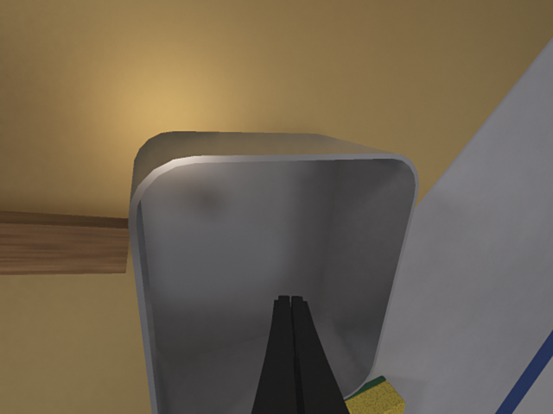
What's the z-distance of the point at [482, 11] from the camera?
Roughly 20.3 cm
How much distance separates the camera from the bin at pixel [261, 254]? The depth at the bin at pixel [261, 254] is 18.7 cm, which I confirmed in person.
18.7 cm
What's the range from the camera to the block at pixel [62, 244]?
Roughly 12.9 cm
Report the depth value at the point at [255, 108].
Roughly 15.5 cm
